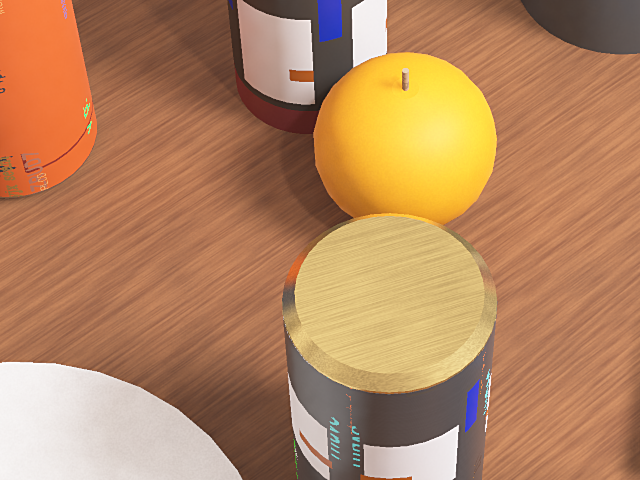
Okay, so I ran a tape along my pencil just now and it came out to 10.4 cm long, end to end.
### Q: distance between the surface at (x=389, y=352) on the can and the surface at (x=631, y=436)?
15.6 cm.

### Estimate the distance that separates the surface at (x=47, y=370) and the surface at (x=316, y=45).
16.3 cm.

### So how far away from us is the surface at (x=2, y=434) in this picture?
65 cm.

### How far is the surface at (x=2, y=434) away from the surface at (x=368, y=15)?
21.3 cm.

